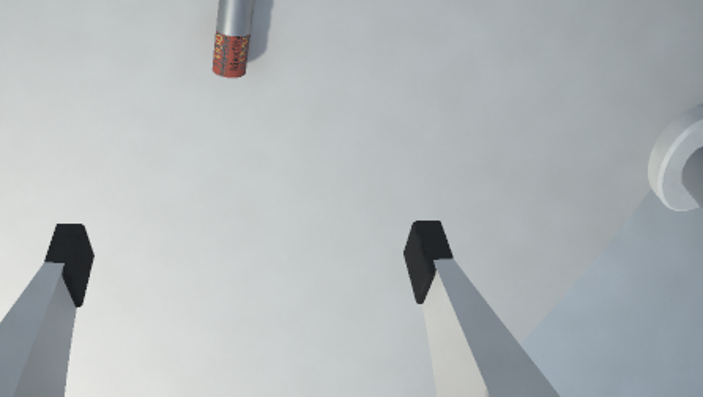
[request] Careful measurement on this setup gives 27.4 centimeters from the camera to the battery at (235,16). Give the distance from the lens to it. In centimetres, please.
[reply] 27.4 centimeters
